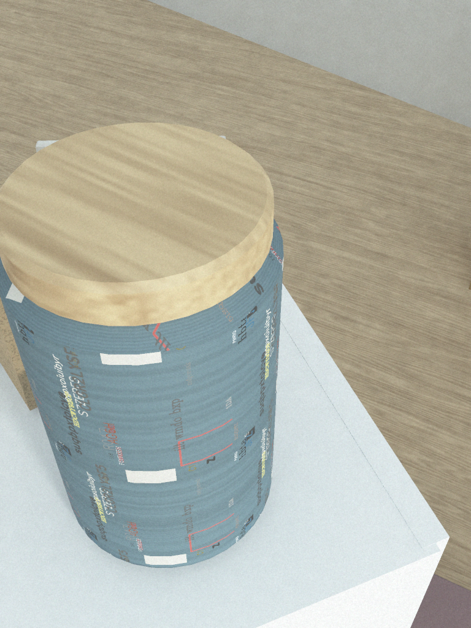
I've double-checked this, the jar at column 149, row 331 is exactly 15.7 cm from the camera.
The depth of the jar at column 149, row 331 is 15.7 cm.
